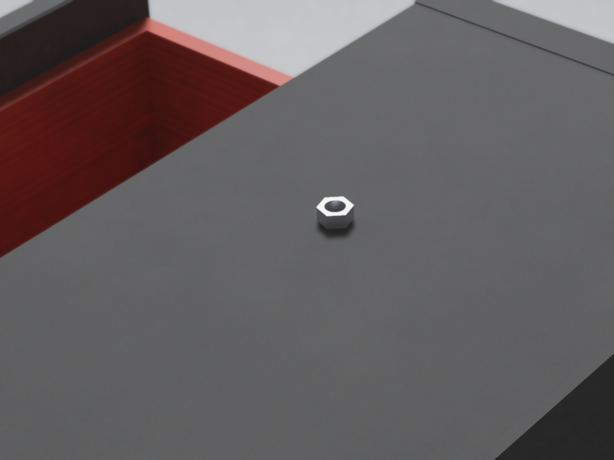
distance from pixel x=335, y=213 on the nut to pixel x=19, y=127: 20 cm
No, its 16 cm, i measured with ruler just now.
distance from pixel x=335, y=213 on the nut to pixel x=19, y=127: 16 cm
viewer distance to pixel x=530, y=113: 49 cm
